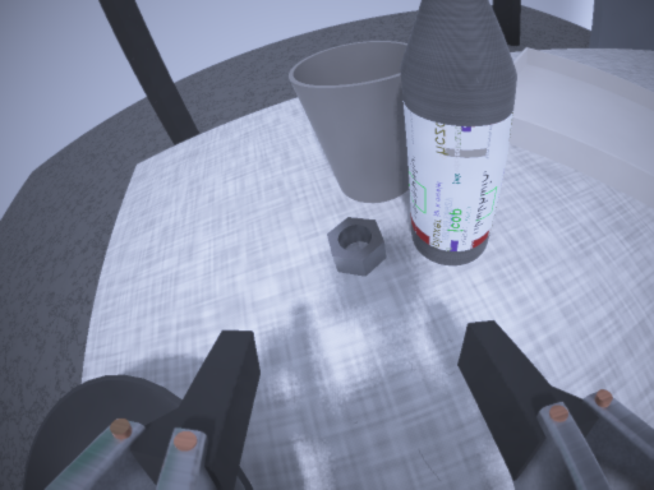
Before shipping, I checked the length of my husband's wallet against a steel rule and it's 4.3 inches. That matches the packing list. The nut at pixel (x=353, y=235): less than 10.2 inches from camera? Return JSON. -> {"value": true}
